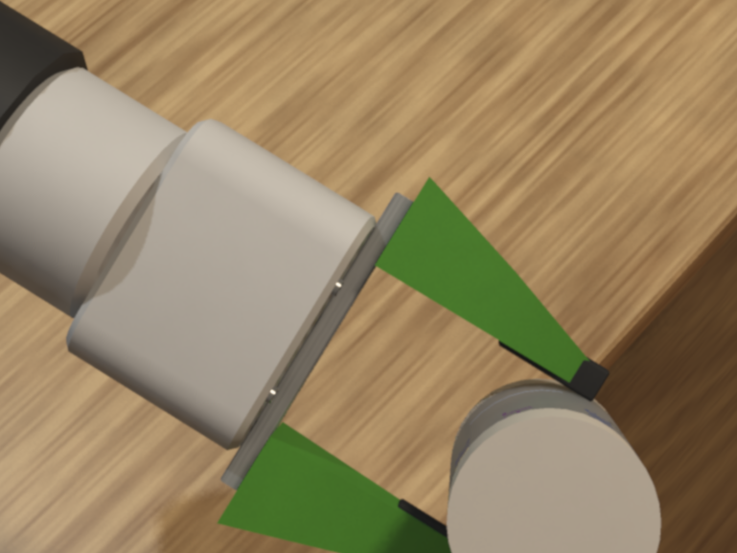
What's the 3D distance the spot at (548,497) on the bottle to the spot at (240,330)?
~9.5 centimeters
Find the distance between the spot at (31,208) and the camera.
~39.4 centimeters
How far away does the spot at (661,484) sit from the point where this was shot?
~134.5 centimeters
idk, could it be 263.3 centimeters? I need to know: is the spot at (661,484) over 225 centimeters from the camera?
no
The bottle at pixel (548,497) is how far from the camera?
~36 centimeters
